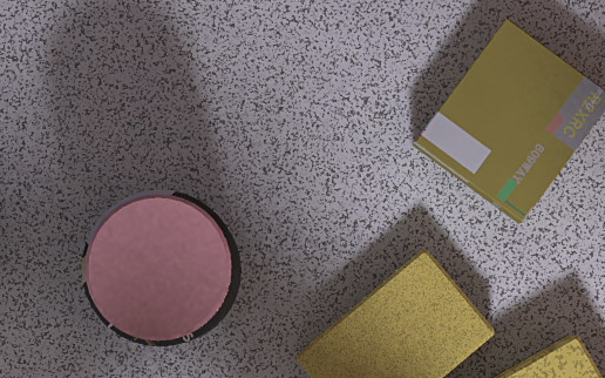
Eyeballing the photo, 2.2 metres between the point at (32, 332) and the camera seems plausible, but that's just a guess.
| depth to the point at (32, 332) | 1.4 metres |
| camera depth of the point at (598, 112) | 1.4 metres |
